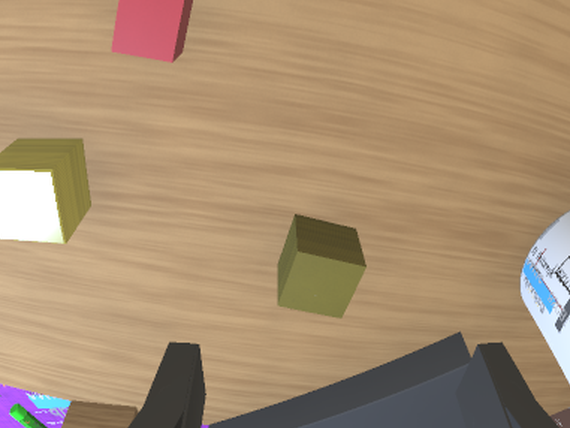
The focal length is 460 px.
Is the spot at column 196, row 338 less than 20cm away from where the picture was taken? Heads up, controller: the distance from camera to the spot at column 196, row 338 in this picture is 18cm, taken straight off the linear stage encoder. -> Yep.
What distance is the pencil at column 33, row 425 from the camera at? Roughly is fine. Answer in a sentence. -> The camera is separated from the pencil at column 33, row 425 by 21cm.
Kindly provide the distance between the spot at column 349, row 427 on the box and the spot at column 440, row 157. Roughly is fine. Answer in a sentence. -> The spot at column 349, row 427 on the box and the spot at column 440, row 157 are 12cm apart.
